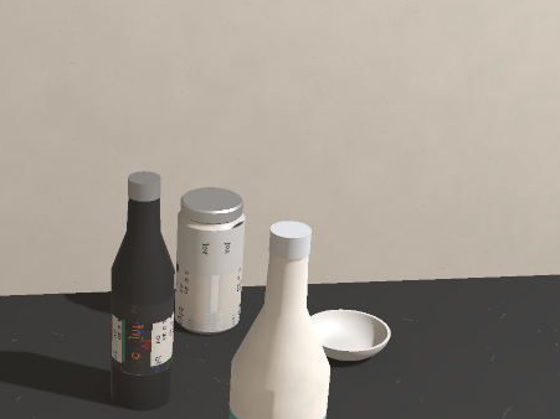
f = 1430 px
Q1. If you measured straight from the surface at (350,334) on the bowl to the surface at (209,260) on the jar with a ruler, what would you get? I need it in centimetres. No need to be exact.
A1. 18 centimetres

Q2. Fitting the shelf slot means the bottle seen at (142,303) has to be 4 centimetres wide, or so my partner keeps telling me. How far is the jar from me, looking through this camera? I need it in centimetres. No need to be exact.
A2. 148 centimetres

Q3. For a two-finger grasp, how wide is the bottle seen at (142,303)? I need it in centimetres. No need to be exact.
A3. 6 centimetres

